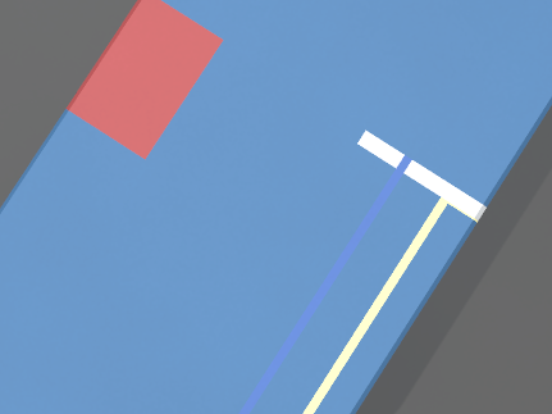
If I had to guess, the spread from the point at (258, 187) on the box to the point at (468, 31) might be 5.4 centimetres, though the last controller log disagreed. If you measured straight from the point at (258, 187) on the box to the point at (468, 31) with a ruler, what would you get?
4.6 centimetres
